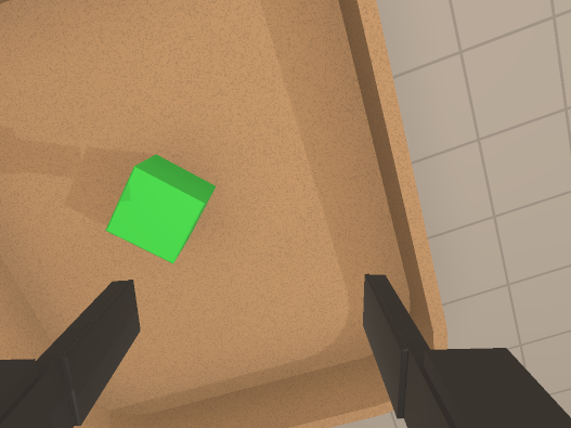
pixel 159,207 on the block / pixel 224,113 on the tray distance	0.06m
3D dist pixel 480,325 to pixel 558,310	0.05m
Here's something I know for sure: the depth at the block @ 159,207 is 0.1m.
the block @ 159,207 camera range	0.1m
